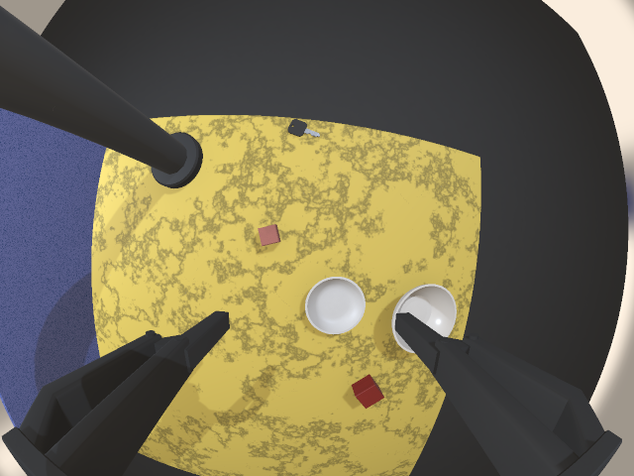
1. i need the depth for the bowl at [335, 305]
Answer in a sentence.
The distance from the camera to the bowl at [335, 305] is 13.8 inches.
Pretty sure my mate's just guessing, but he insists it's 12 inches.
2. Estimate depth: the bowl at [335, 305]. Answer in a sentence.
Seen from the camera, the bowl at [335, 305] lies at a depth of 13.8 inches.
